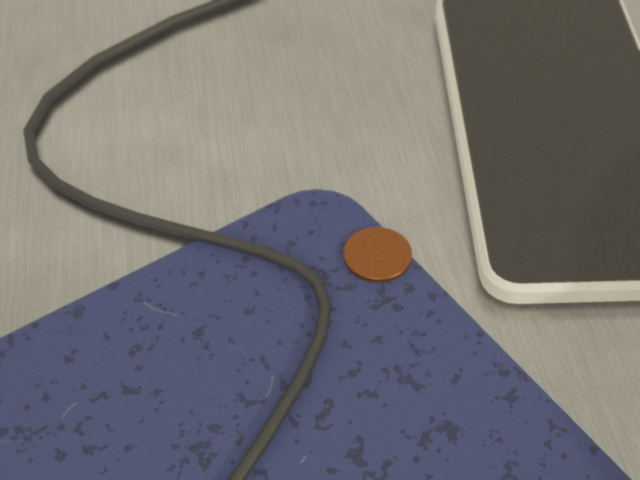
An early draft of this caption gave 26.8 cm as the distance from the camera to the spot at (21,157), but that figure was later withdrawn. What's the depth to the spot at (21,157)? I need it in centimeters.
About 30.4 cm.

